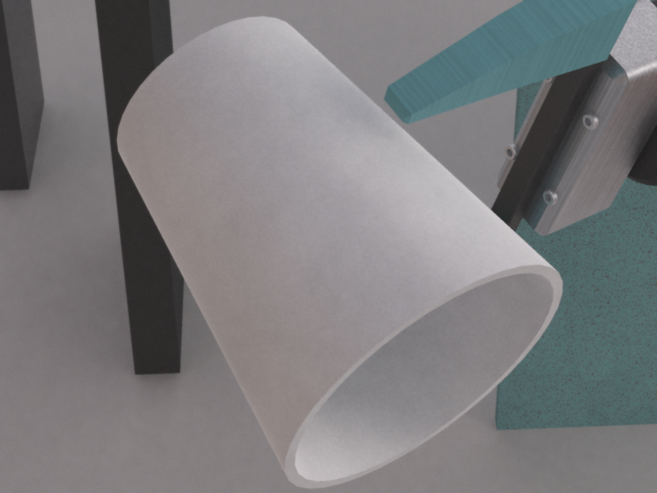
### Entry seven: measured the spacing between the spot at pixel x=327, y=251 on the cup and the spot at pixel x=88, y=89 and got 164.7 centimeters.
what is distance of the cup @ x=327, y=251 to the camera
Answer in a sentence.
Measured from the camera, the cup @ x=327, y=251 is 28.6 centimeters away.

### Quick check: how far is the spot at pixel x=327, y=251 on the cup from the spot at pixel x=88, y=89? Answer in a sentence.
The straight-line distance between the spot at pixel x=327, y=251 on the cup and the spot at pixel x=88, y=89 is 164.7 centimeters.

